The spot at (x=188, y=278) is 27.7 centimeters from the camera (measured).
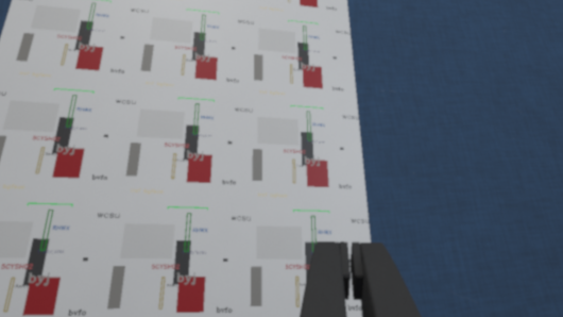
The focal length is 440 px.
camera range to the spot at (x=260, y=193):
30.7 centimeters
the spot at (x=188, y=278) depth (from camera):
27.7 centimeters
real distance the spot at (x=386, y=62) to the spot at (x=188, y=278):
23.5 centimeters
